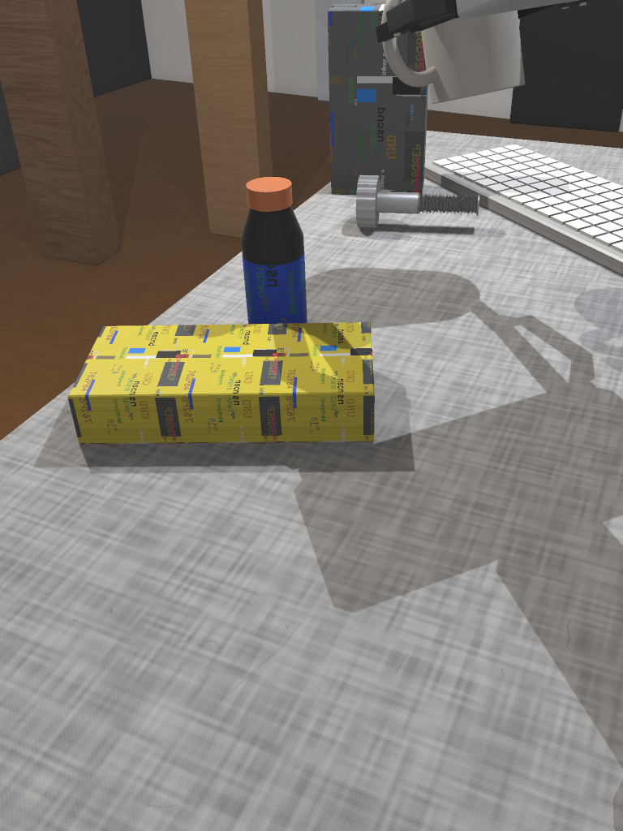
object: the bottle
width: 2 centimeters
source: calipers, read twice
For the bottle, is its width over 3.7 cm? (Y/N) N
